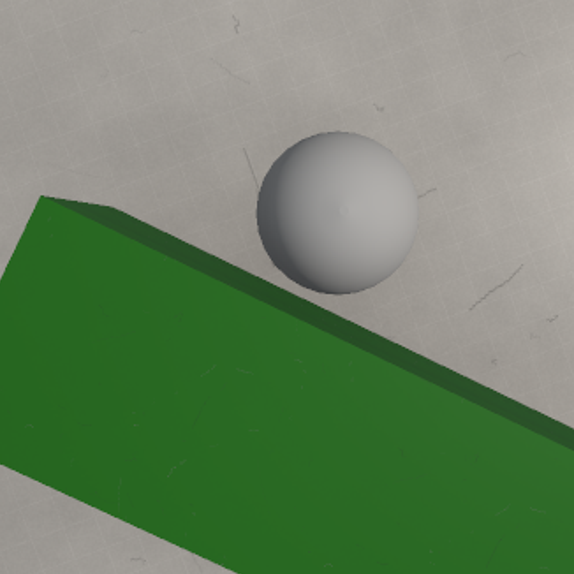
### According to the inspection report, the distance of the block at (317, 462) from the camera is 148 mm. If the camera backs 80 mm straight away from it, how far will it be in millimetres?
228

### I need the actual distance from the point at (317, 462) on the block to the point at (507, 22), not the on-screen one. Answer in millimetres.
146

